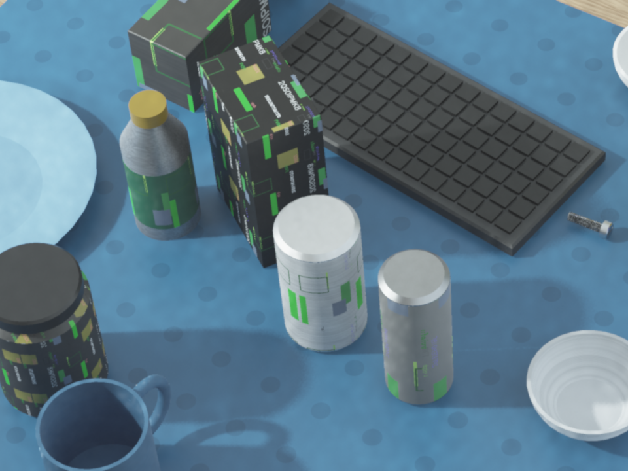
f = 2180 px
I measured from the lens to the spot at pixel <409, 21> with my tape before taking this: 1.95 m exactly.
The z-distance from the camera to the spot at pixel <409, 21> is 1.95 m.
